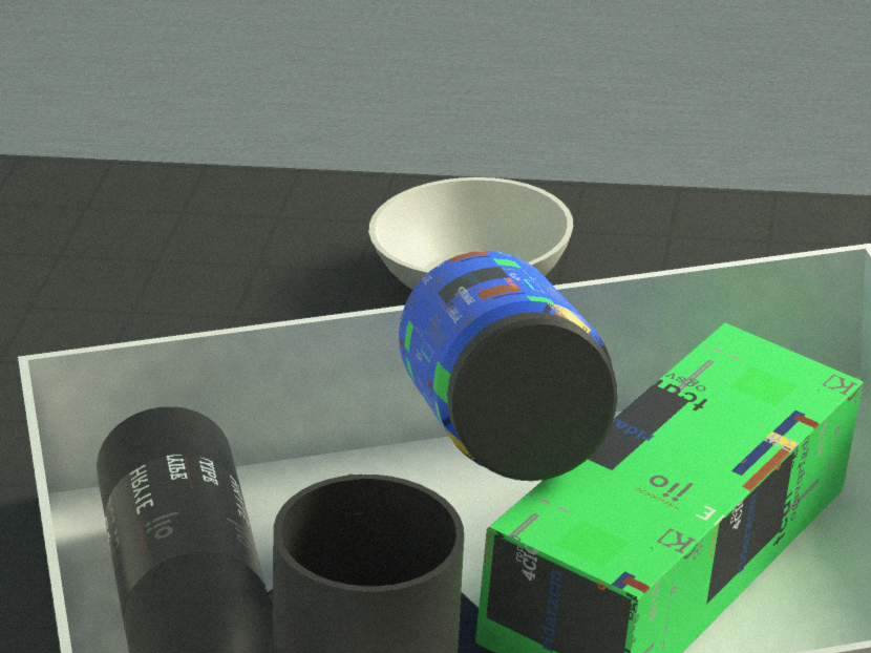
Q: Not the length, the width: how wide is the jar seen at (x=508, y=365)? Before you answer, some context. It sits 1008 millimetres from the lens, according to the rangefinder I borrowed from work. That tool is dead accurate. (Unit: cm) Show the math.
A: Depth ≈ 100.8 cm (given)
Opposite edges: (434, 414), (581, 316)
Size in the image = sqrt((581 - 434)^2 + (414 - 316)^2) = 177 px
Focal length ≈ 2820 px
True size = depth * size in the image / focal length = 100.8 * 177 / 2820 = 6.3 cm
